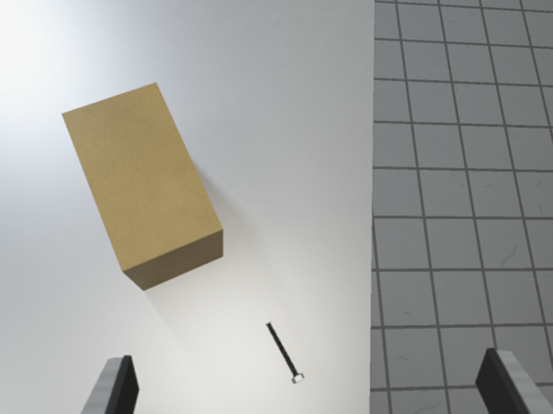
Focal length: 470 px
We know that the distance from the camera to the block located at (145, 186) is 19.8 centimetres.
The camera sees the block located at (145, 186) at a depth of 19.8 centimetres.
